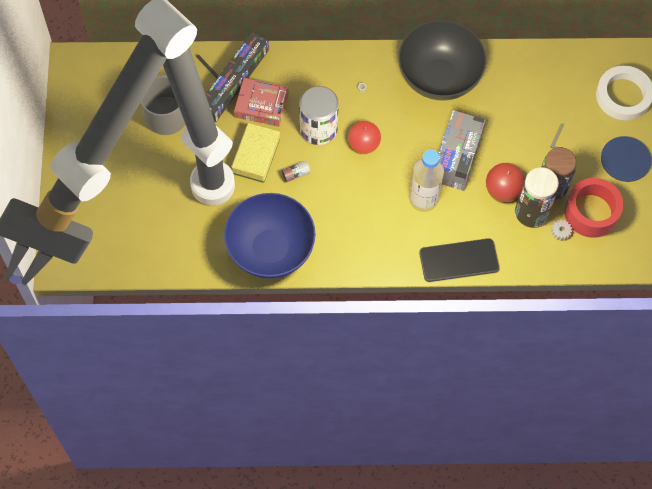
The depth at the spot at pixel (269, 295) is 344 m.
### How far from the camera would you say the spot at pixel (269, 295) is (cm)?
That 344 m doesn't fit this picture. I'd estimate 344 cm.

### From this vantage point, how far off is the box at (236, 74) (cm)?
roughly 281 cm

